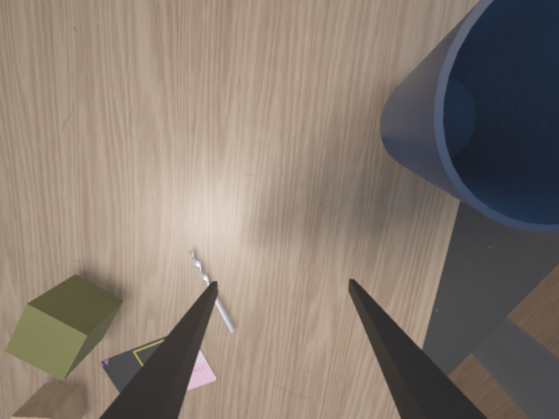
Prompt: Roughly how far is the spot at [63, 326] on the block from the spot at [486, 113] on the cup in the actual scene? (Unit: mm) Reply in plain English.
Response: Going straight from the spot at [63, 326] on the block to the spot at [486, 113] on the cup covers 303 millimetres.

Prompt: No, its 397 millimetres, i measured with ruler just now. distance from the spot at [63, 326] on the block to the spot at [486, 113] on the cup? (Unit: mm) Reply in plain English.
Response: Going straight from the spot at [63, 326] on the block to the spot at [486, 113] on the cup covers 397 millimetres.

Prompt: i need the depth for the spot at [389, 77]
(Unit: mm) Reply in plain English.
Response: The depth at the spot at [389, 77] is 243 millimetres.

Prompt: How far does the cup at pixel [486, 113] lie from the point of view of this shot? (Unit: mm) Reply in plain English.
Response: Measured from the camera, the cup at pixel [486, 113] is 232 millimetres away.

